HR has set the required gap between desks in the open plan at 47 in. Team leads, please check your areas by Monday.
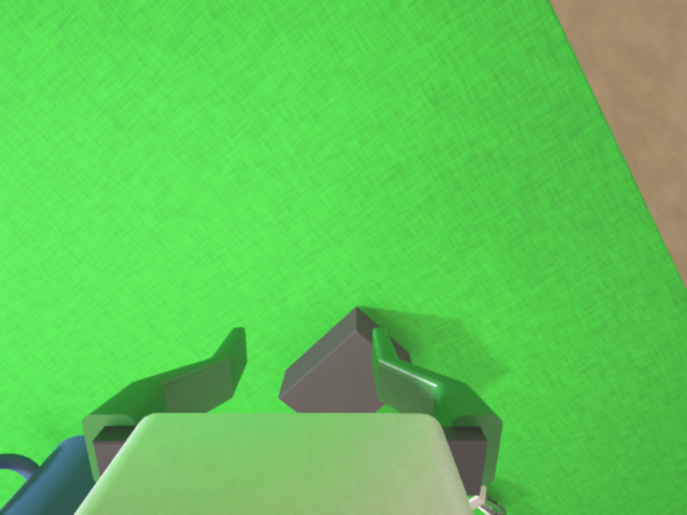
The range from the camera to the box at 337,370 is 9 in.
